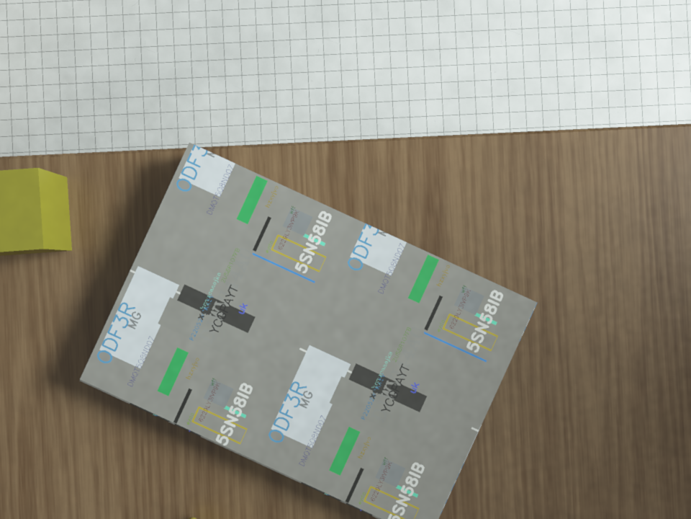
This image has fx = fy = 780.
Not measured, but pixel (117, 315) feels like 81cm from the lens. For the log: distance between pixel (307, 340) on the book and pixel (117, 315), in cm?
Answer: 10.2
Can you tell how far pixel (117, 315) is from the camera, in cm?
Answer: 41.9
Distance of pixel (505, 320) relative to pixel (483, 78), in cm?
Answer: 73.6
